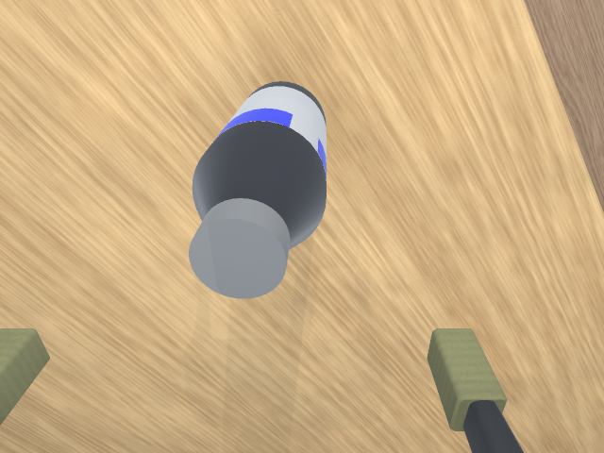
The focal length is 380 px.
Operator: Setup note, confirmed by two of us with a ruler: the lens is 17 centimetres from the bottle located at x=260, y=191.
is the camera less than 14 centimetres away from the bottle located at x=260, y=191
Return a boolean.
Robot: false
